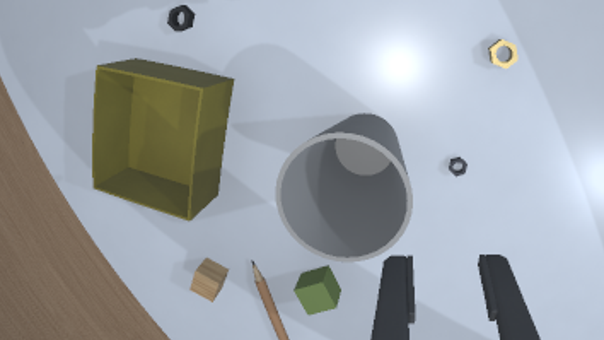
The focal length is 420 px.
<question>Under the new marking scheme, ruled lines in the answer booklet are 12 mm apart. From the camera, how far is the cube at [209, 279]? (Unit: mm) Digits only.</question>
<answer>375</answer>
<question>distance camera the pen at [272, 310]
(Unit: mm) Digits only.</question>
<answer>389</answer>
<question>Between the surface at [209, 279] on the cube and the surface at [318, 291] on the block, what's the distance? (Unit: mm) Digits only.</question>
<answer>104</answer>
